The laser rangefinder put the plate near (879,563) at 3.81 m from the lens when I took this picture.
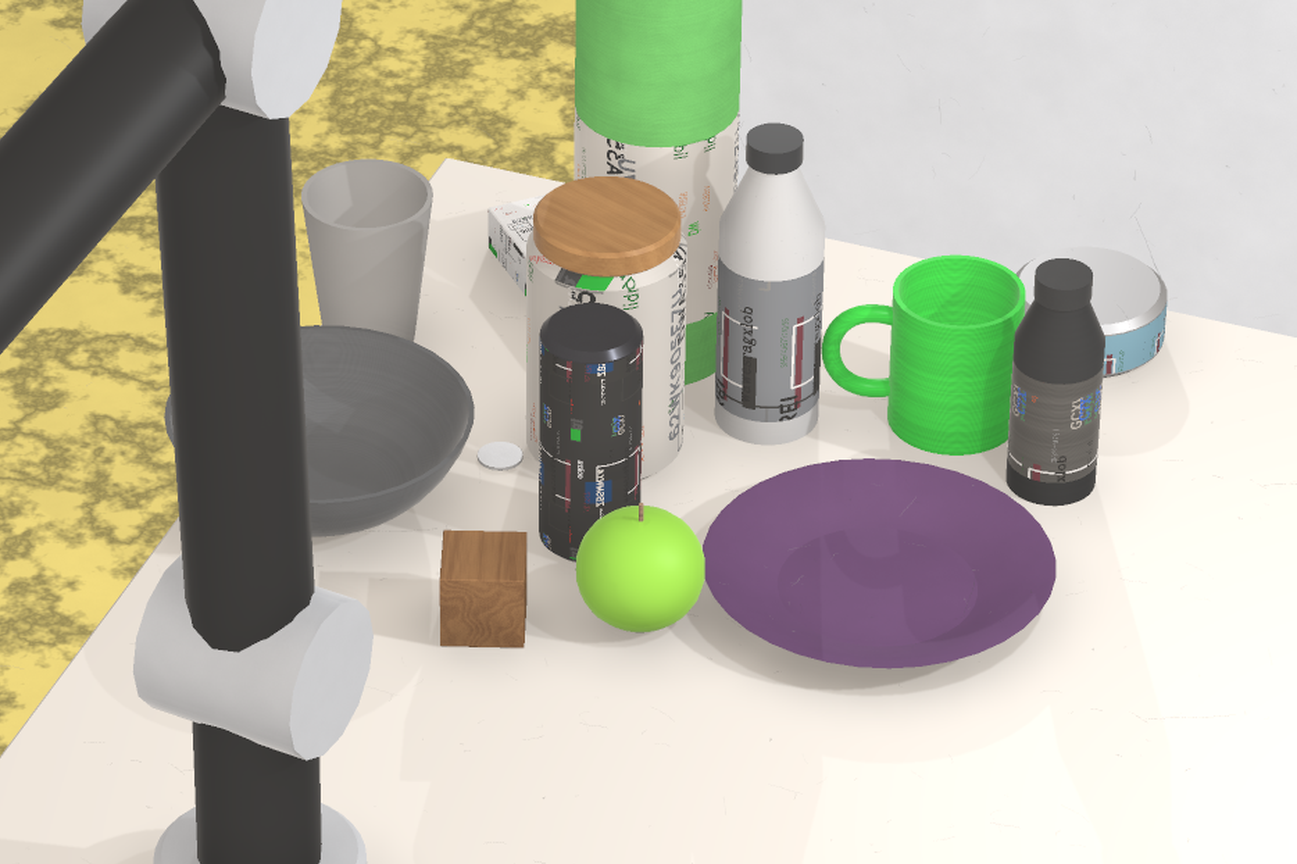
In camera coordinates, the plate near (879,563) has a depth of 3.81 m.
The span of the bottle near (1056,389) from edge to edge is 0.06 m.
